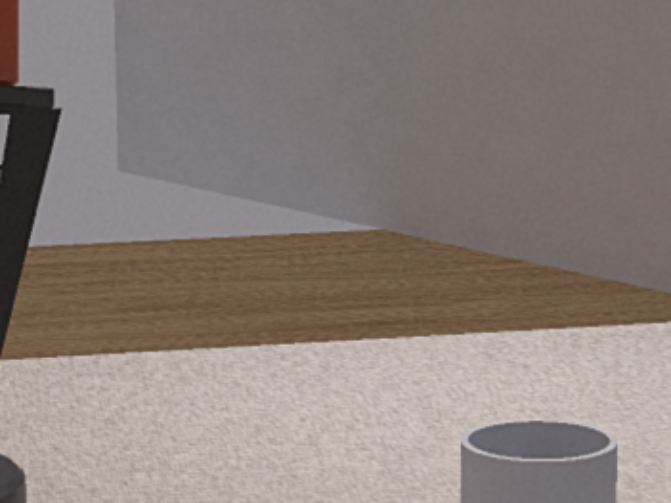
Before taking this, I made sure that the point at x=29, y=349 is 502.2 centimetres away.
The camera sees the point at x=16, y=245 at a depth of 90.1 centimetres.
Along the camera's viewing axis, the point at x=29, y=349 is 502.2 centimetres out.
